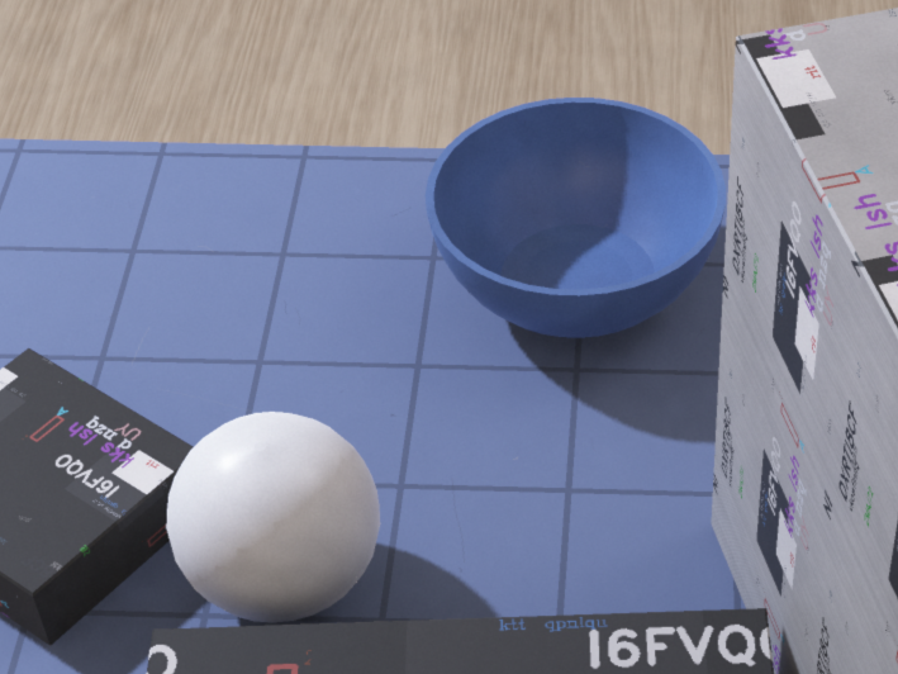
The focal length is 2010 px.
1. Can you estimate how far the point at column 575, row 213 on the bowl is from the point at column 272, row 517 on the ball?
~0.22 m
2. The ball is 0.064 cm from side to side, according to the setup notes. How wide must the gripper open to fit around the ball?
Roughly 0.064 m. The 0.064 cm figure must have the wrong number or unit.
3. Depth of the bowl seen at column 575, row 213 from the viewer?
~0.773 m
